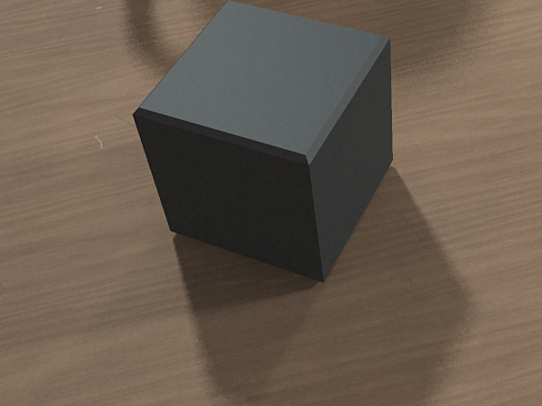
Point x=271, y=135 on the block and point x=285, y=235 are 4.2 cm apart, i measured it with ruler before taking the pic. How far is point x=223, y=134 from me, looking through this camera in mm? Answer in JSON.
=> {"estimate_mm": 283}
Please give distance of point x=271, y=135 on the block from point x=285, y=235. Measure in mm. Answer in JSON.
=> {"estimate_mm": 42}
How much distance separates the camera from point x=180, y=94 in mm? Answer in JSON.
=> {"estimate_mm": 297}
